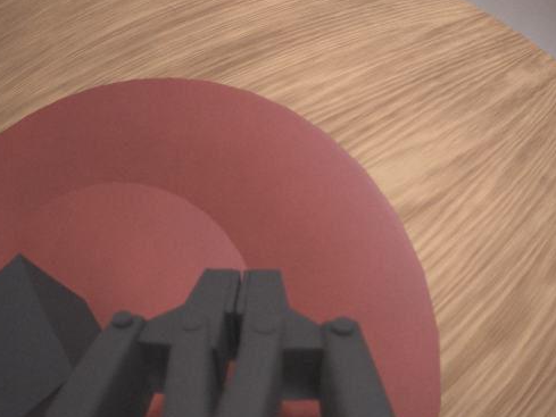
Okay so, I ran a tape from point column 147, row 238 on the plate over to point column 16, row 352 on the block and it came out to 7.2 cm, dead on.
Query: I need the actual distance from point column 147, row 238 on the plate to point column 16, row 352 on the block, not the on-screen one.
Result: Straight line: 7.2 cm.
